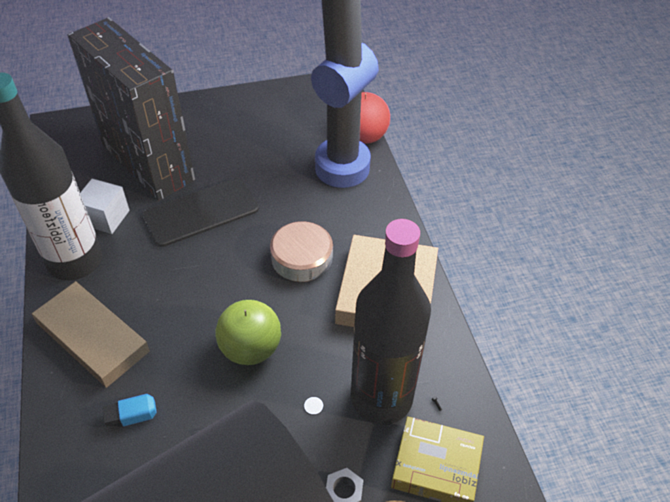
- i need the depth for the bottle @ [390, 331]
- 27 inches.
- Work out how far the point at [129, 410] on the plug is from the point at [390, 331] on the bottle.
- 13.2 inches.
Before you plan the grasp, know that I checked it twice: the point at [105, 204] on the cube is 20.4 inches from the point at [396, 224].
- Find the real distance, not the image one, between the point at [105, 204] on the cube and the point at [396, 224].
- 20.4 inches.
